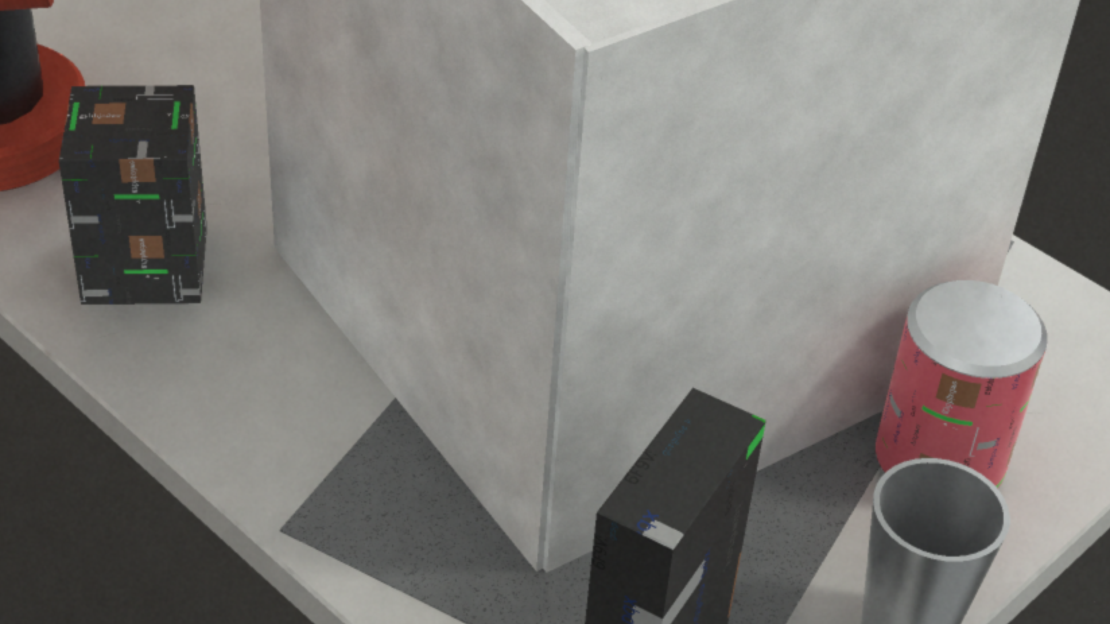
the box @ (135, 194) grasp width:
8 cm
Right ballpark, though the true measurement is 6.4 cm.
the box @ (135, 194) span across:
6.4 cm
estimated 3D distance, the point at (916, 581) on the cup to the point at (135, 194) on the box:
39.4 cm
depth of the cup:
76.3 cm
